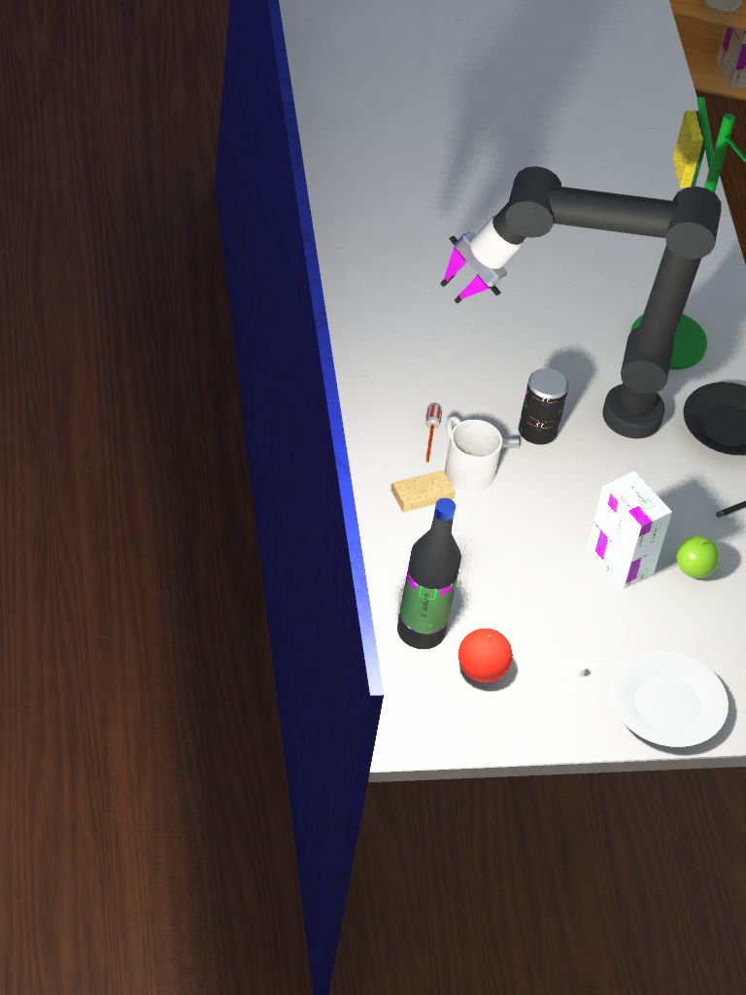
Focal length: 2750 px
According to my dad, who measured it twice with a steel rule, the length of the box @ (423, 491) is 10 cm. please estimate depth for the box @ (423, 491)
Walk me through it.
Actual size ≈ 10.0 cm, as given
Edges: (395, 498), (451, 484)
Apparent size = √((451 − 395)² + (498 − 484)²) = 58 px
Depth = focal length × actual size / apparent size = 2750 × 10.0 / 58 = 474.1 cm
